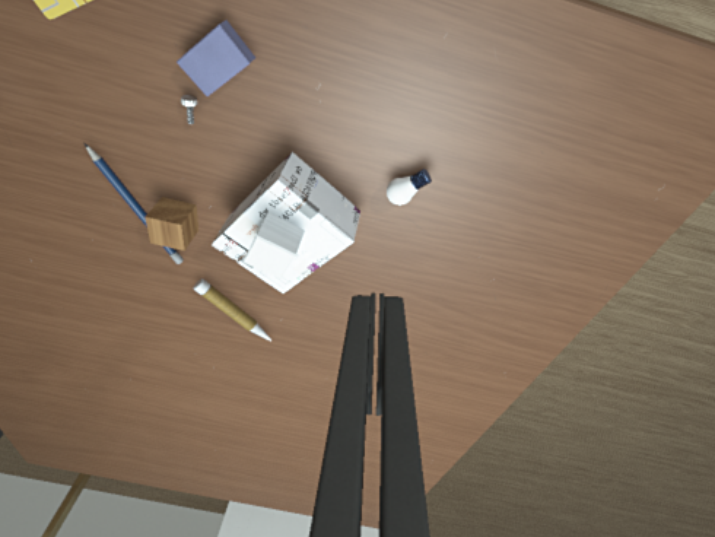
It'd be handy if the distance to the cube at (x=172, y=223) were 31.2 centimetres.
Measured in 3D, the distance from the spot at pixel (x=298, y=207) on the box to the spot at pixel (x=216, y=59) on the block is 12.4 centimetres.
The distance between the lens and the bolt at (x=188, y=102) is 33.8 centimetres.
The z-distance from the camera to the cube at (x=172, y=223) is 40.2 centimetres.
